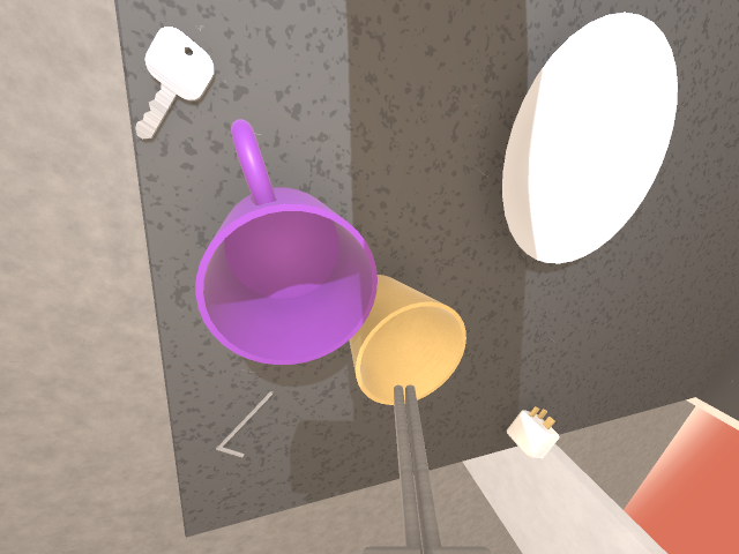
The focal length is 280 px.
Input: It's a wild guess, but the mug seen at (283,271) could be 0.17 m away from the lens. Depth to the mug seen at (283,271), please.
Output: roughly 0.21 m
